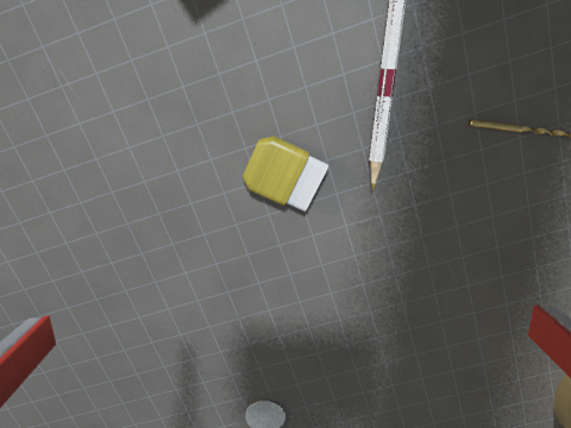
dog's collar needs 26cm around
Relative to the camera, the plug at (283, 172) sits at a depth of 19.2cm.
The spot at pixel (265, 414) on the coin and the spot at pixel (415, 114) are 20cm apart.
